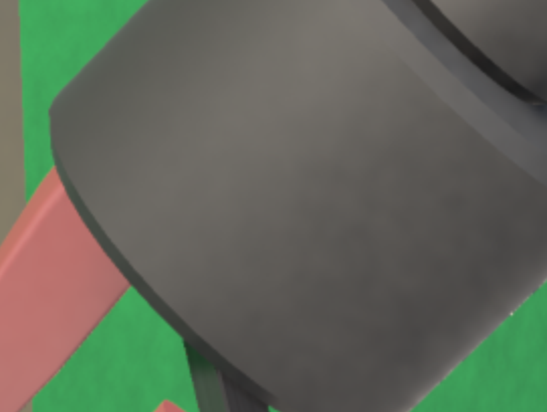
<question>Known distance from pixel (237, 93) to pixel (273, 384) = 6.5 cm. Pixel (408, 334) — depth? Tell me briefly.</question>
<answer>The scene depth at pixel (408, 334) is 57.8 cm.</answer>
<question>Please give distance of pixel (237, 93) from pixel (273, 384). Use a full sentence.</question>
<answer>The direct distance between pixel (237, 93) and pixel (273, 384) works out to 6.5 cm.</answer>
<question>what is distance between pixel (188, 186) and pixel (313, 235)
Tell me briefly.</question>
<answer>As the crow flies, pixel (188, 186) to pixel (313, 235) is 2.9 cm.</answer>
